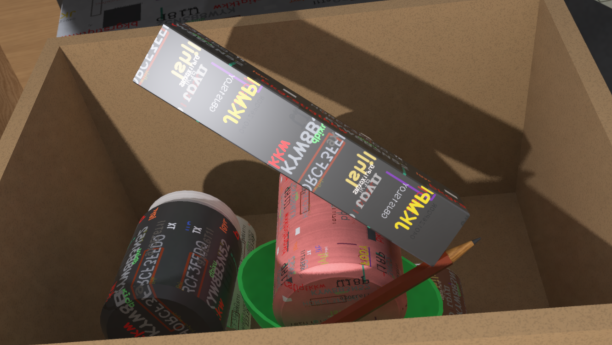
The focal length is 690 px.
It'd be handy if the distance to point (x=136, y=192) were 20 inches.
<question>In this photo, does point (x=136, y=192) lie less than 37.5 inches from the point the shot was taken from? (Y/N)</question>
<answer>Y</answer>
